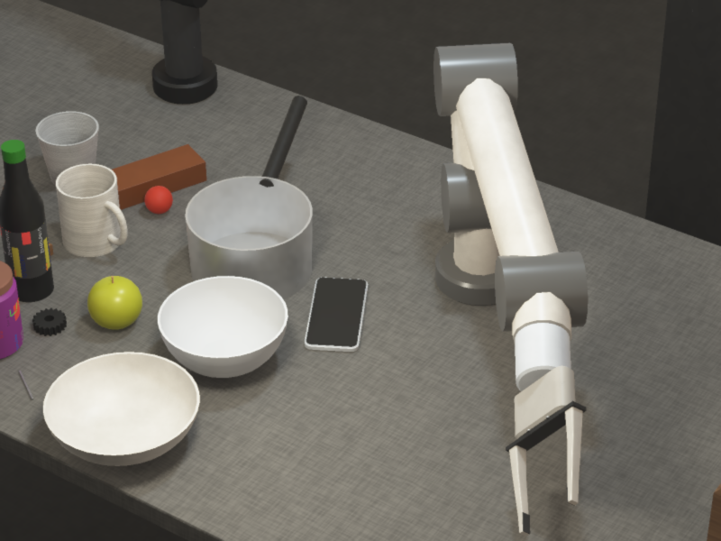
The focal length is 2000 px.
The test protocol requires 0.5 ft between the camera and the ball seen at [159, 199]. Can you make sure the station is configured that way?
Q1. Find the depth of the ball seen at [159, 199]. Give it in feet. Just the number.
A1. 9.2

